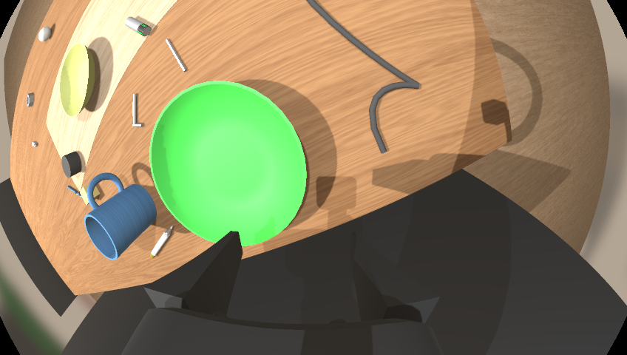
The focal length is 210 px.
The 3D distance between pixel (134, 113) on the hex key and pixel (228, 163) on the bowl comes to 16cm.
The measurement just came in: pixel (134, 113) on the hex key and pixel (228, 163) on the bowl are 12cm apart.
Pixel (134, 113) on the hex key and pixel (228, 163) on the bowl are 12cm apart.
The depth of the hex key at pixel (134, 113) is 16cm.
